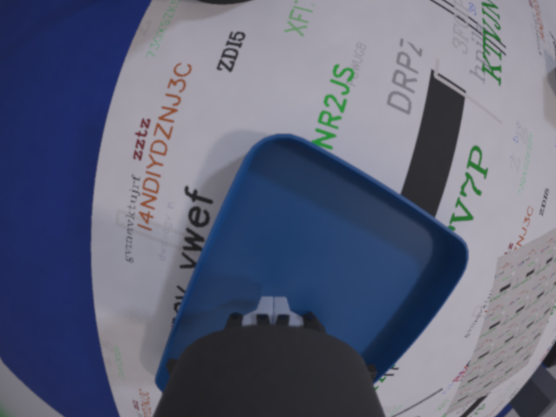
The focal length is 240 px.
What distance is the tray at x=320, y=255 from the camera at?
around 15.9 cm
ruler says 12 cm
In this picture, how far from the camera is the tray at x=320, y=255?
12 cm
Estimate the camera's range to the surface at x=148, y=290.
around 12.9 cm
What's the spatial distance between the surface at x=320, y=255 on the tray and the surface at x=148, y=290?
around 10.5 cm
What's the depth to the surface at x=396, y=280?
around 12.3 cm
